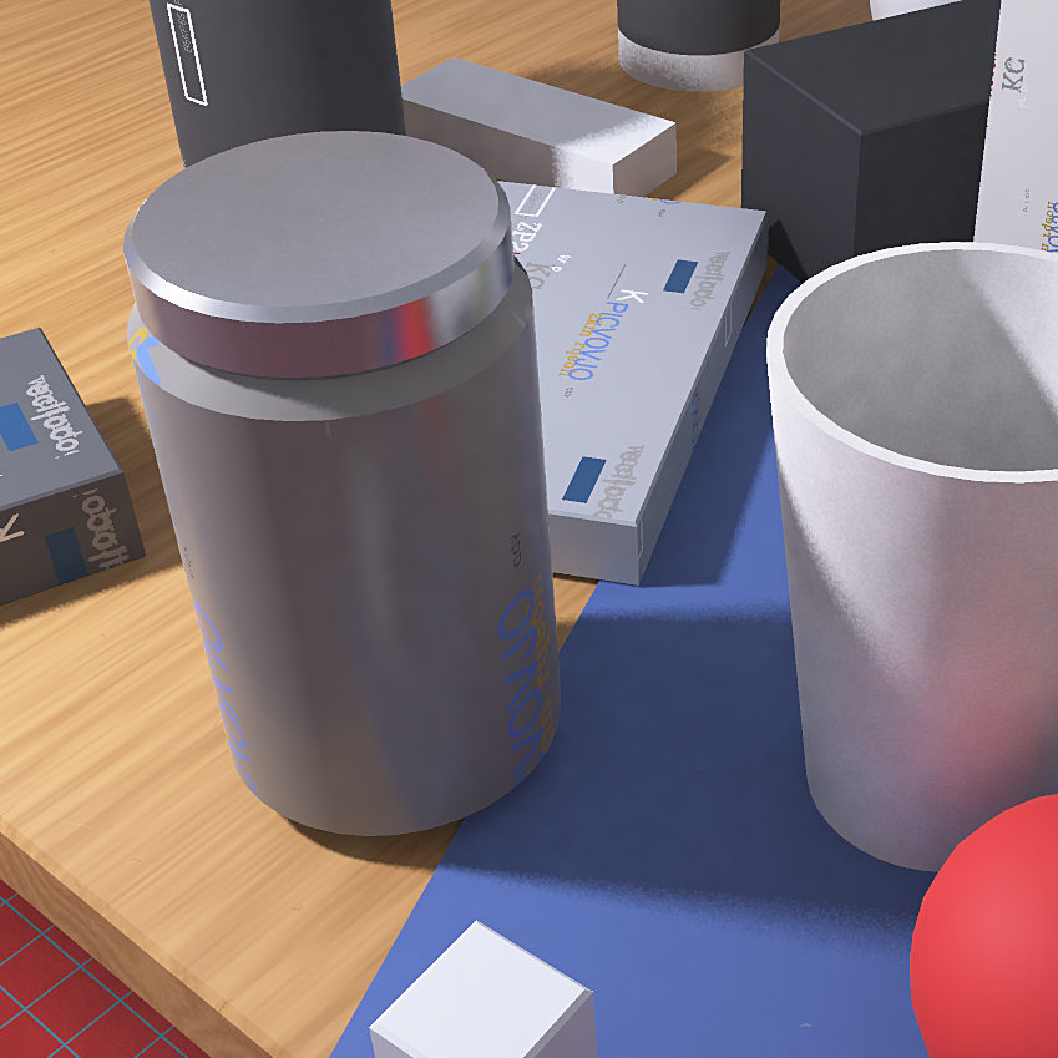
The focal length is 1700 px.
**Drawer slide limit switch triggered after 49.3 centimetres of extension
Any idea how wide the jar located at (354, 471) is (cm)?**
7.2

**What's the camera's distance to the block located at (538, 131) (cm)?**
59.7

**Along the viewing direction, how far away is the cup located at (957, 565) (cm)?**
29.7

